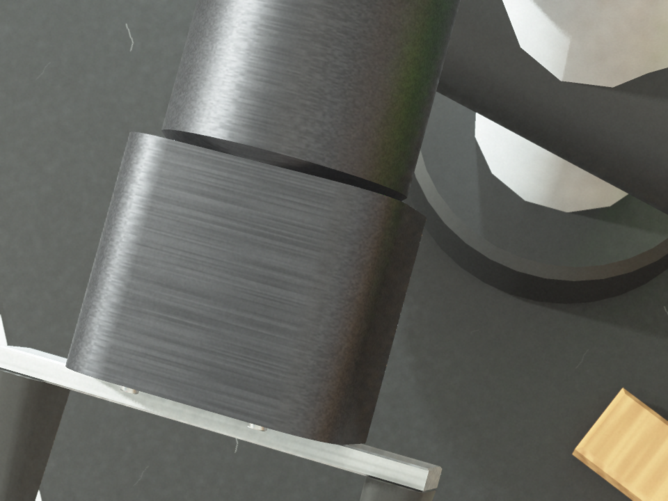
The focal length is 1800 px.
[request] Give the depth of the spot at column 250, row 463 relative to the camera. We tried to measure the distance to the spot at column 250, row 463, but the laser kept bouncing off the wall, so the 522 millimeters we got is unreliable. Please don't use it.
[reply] It's roughly 670 millimeters from the lens.
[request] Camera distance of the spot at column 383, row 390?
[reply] 680 millimeters from the camera.
